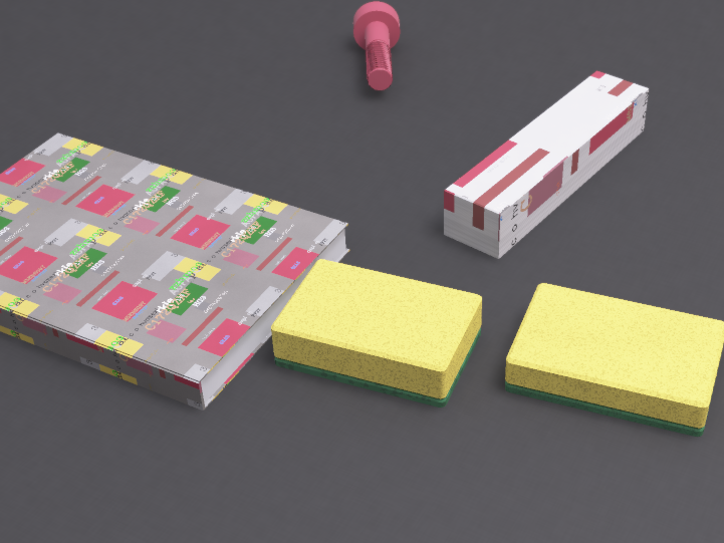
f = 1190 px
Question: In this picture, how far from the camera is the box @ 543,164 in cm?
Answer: 78.5 cm

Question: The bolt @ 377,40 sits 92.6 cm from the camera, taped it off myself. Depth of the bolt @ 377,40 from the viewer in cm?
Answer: 92.6 cm

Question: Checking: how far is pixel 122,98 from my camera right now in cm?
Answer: 92.5 cm

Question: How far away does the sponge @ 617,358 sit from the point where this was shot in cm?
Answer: 64.2 cm

